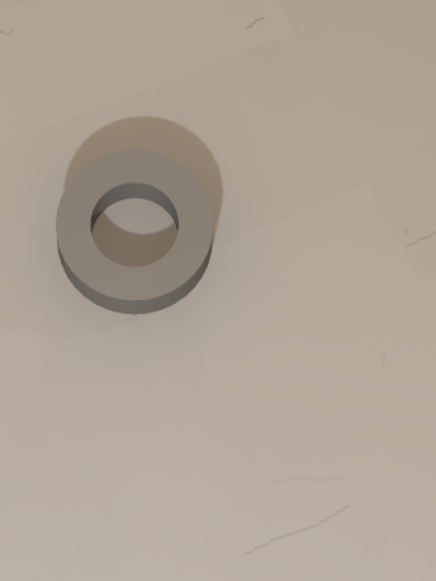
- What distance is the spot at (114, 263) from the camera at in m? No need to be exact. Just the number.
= 1.15
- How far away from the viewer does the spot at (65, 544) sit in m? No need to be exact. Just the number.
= 1.14
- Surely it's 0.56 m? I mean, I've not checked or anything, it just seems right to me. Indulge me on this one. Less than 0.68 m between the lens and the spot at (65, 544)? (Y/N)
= N
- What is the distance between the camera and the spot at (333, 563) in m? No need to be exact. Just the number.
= 1.14
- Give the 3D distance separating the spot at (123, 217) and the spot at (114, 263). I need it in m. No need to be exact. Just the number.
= 0.03
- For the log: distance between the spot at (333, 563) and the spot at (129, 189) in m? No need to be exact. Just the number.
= 0.16
